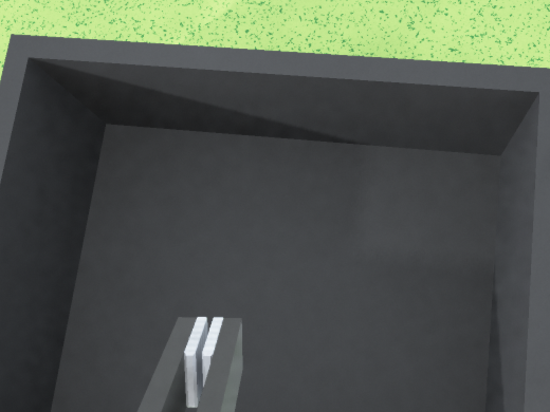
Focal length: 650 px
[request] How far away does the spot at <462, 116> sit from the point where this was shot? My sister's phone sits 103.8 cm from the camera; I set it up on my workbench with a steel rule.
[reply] 18.9 cm.
